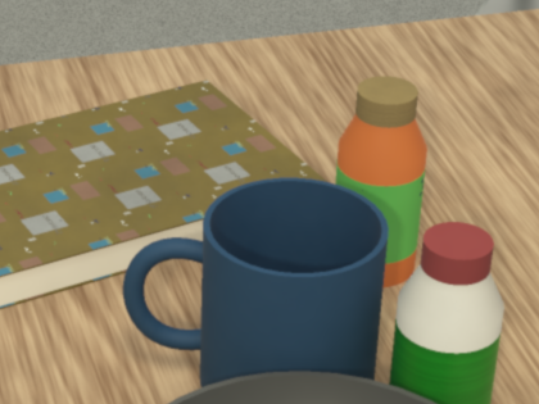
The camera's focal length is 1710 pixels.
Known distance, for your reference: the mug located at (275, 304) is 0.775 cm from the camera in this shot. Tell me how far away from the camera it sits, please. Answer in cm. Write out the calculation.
0.775 cm can't be right, so I'll go by the picture.
Physical size ≈ 12.0 cm
Edge pixels: (123, 287), (383, 277)
Size in pixels = √((383 - 123)² + (287 - 277)²) = 260 px
Depth = focal length · physical size / size in pixels = 1710 · 12.0 / 260 = 78.9 cm
